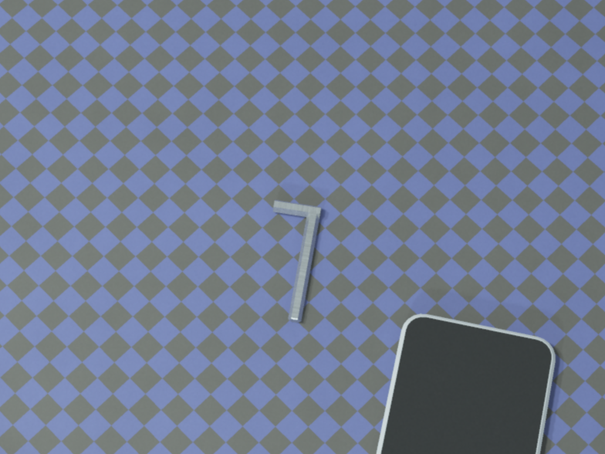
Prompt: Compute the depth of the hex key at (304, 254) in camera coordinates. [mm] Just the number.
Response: 840

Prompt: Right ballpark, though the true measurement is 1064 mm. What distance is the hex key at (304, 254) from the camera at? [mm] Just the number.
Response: 1064

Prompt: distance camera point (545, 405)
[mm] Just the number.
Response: 1025

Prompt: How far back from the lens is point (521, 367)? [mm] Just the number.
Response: 1033

